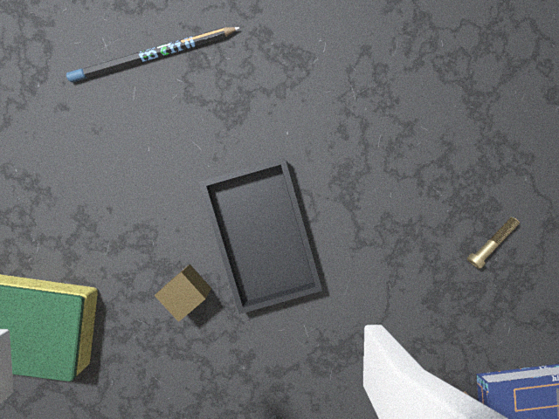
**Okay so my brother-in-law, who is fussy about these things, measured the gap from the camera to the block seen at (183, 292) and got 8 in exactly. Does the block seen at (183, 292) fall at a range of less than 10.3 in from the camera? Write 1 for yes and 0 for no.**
1

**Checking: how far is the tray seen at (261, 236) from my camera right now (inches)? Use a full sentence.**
The distance from the camera to the tray seen at (261, 236) is 8.7 in.

